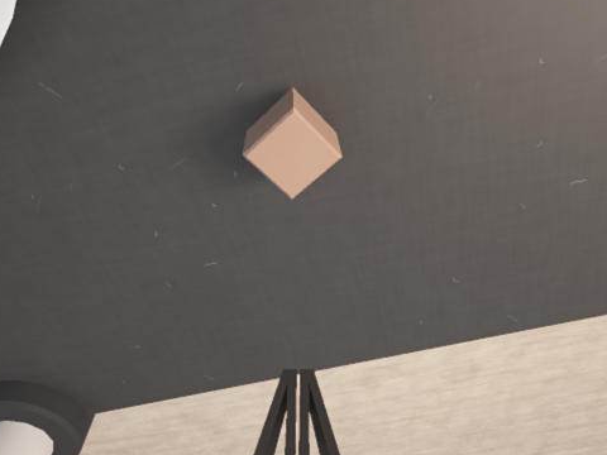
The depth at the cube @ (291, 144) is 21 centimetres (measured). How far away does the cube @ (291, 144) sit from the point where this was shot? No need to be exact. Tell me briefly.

That's given as 21 centimetres.

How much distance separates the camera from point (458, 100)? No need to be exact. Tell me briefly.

24 centimetres from the camera.

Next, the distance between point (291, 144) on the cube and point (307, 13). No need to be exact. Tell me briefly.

6 centimetres

